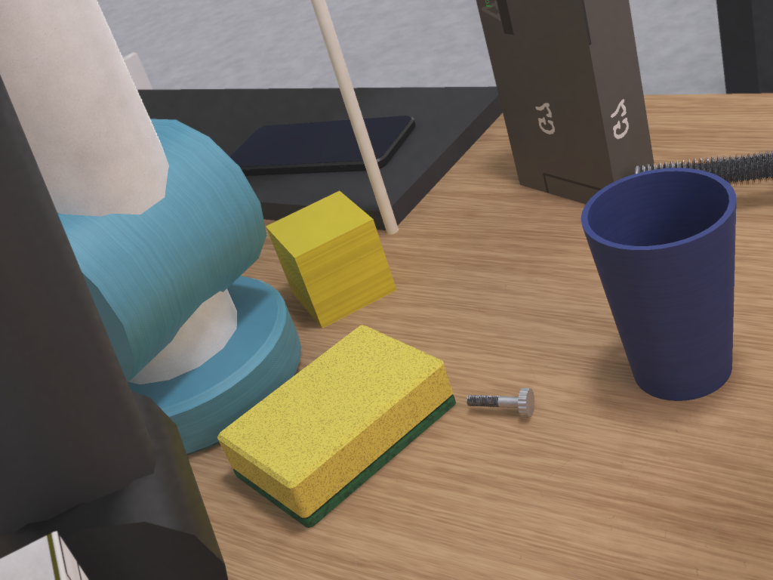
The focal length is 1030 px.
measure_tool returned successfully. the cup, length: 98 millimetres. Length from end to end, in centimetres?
9.8 cm
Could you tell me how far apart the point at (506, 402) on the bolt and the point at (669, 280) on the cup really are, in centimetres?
Around 9.9 cm
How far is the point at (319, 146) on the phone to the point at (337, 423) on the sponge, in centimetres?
Around 30.5 cm
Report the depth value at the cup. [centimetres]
Around 39.8 cm
